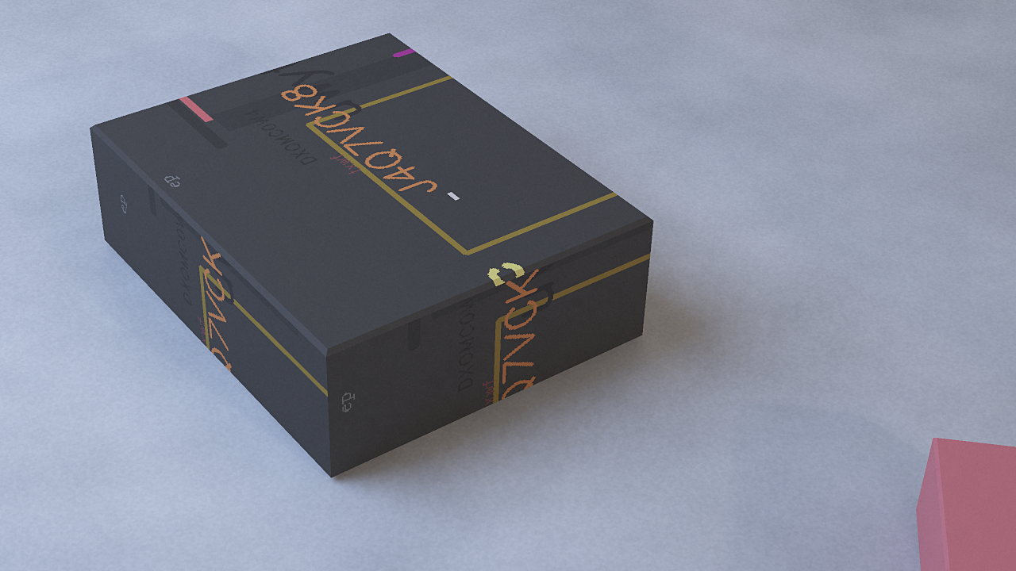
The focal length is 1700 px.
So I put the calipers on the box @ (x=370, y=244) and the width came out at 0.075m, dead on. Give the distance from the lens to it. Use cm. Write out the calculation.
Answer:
Real span ≈ 7.5 cm (as stated)
Opposite edges: (179, 317), (549, 146)
Span in the image = √((549 − 179)² + (317 − 146)²) = 408 px
Depth = focal length × real span ÷ span in the image = 1700 × 7.5 ÷ 408 = 31.2 cm
